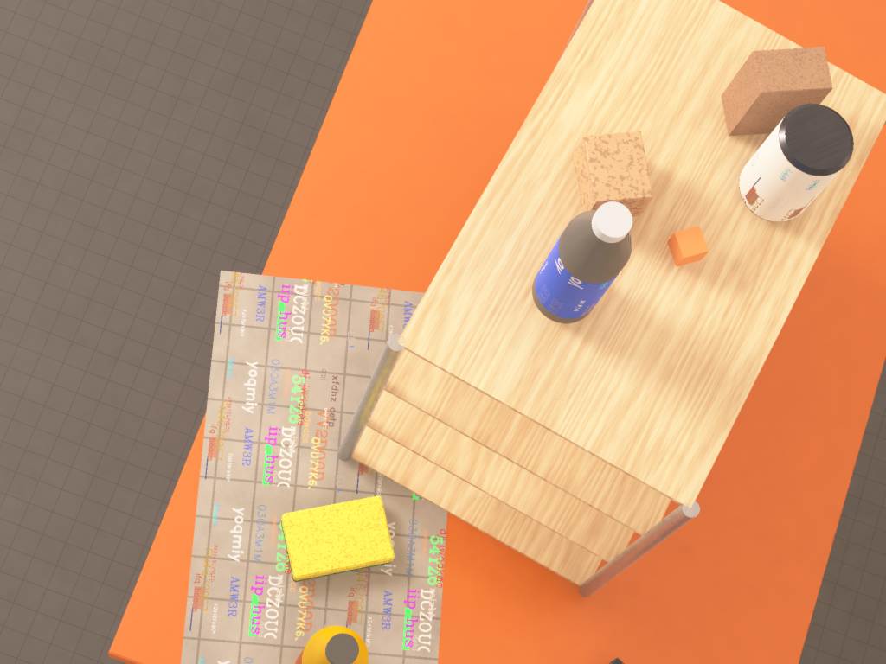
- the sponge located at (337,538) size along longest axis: 0.11m.
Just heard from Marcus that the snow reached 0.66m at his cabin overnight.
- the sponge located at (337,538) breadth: 0.07m.
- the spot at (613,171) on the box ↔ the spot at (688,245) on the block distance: 0.09m.
